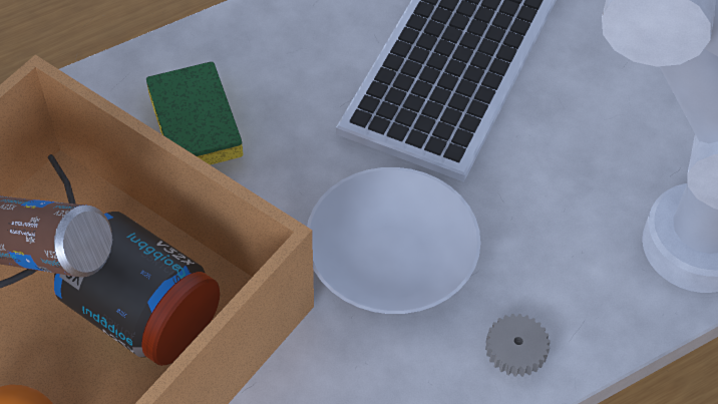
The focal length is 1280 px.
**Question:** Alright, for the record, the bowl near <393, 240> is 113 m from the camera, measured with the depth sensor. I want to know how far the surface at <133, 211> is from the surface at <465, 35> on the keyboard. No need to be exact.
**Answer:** Straight line: 37 cm.

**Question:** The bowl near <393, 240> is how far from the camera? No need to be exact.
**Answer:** I think there's been a mix-up: it looks like 113 cm, not 113 m.

